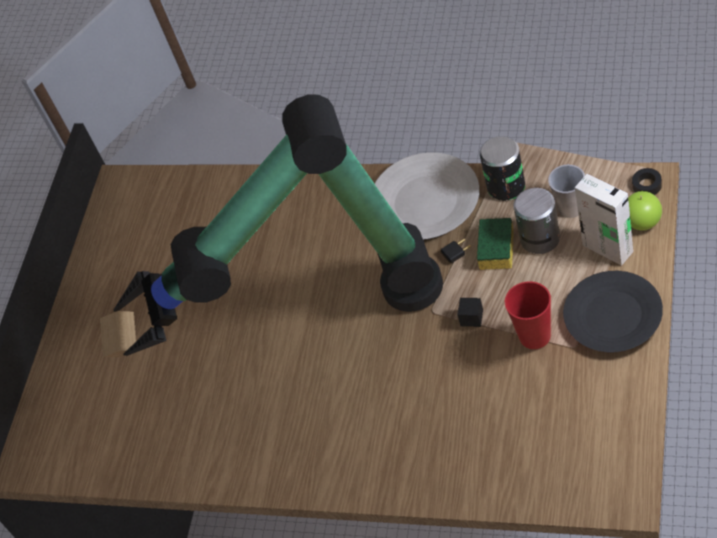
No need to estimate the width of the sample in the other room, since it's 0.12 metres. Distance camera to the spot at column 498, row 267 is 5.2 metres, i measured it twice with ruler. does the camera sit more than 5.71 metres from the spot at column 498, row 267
no
